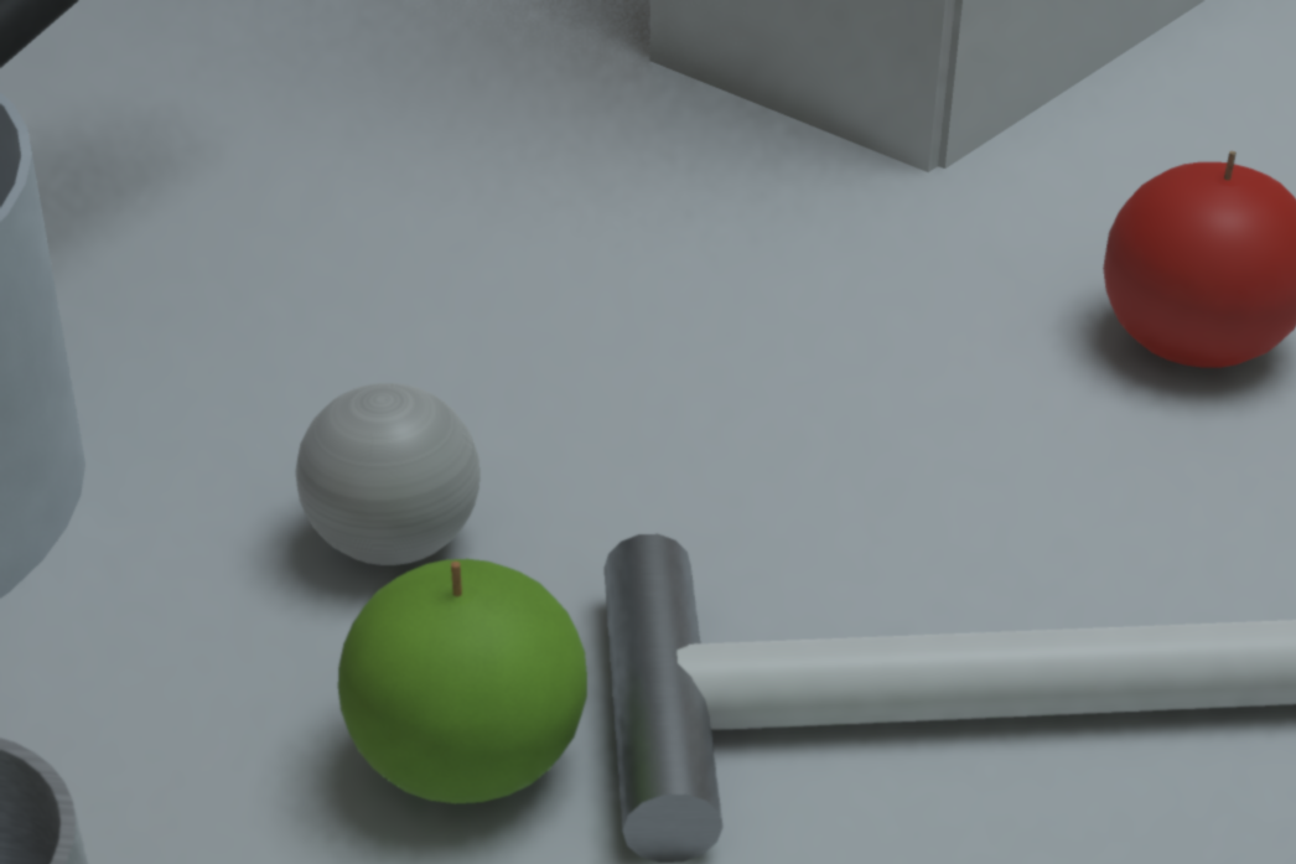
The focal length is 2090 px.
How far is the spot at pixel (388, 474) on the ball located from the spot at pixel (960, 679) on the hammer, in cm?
18 centimeters
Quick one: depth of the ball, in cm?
62.4 centimeters
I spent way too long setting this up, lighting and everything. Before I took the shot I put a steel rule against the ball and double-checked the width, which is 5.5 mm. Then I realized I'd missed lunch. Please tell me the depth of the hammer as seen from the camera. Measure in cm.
59.9 centimeters
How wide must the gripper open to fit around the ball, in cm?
That 5.5 mm doesn't fit this picture. I'd estimate 5.5 centimeters.
